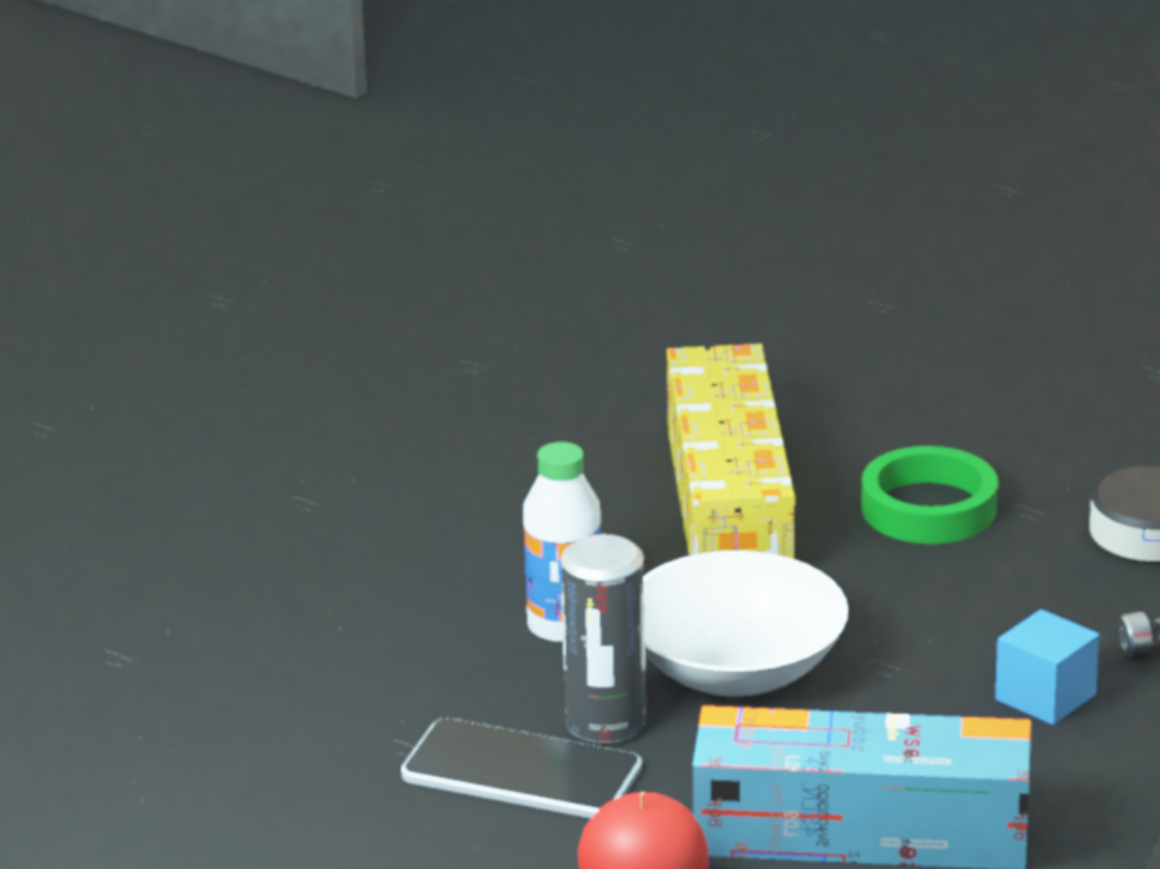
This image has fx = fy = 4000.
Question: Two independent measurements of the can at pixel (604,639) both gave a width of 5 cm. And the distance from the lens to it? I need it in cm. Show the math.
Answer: Real span ≈ 5.0 cm (your figure)
Edge pixels: (564, 640), (644, 639)
Span in pixels = √((644 - 564)² + (640 - 639)²) = 80 px
Depth = focal length × real span / span in pixels = 4000 × 5.0 / 80 = 250.0 cm
